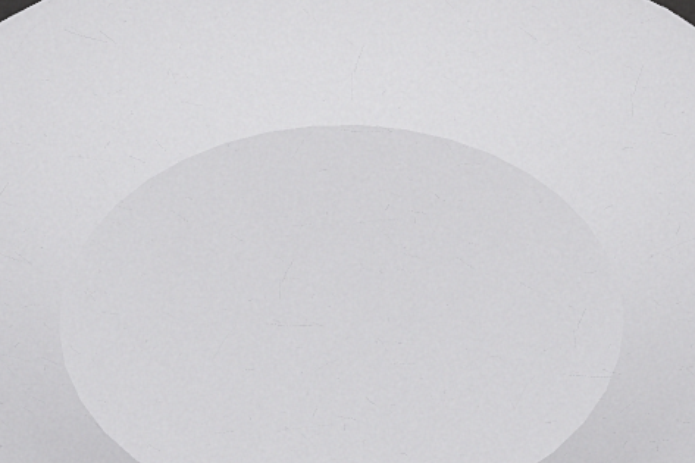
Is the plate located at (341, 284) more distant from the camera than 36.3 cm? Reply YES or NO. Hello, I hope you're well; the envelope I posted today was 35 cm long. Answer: YES.
